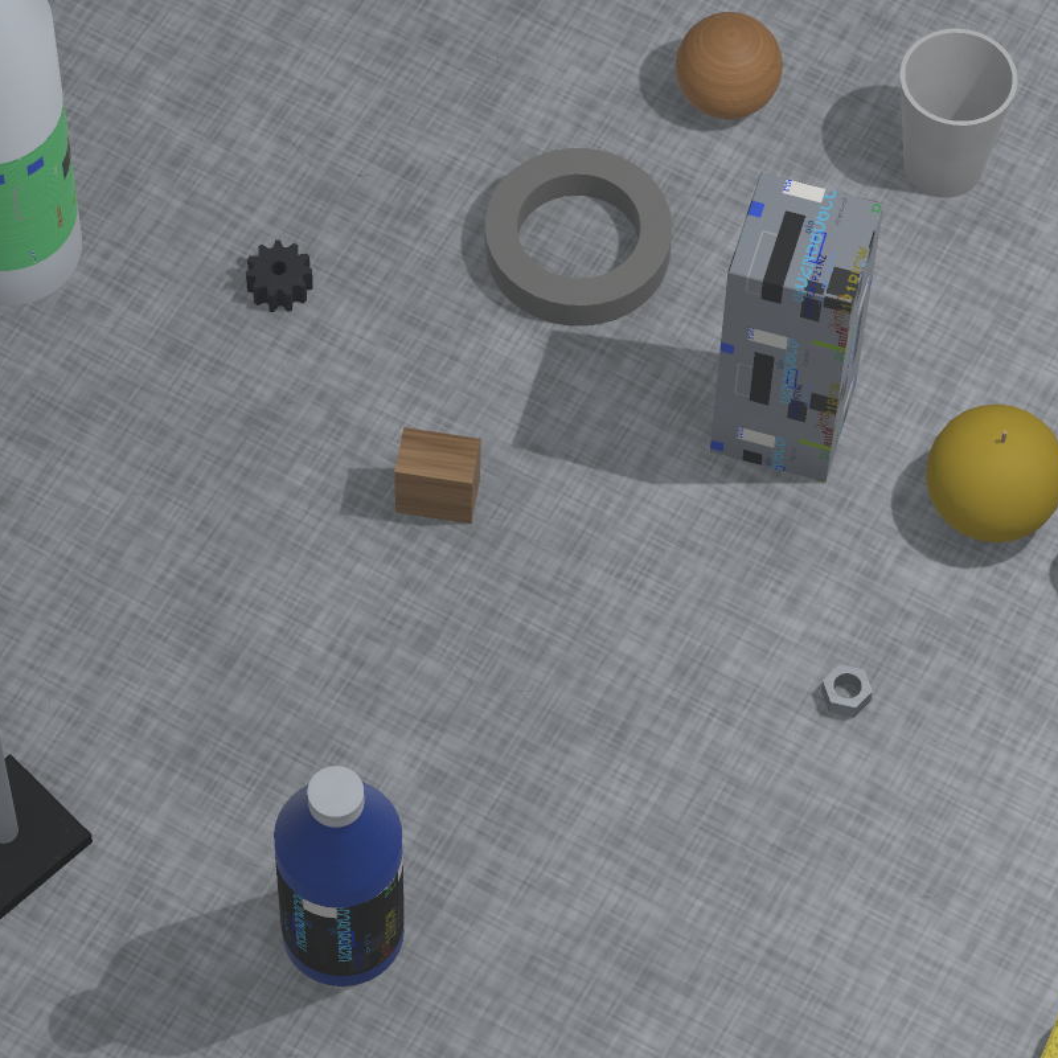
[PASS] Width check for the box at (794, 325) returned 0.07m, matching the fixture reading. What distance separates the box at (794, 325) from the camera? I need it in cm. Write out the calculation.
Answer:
Actual span = 7.0 cm (your figure)
Endpoints: (724, 316), (862, 337)
Span in pixels = sqrt((862 - 724)^2 + (337 - 316)^2) = 140 px
Focal length: about 4470 px
Distance = focal length * actual span / span in pixels = 4470 * 7.0 / 140 = 223.5 cm
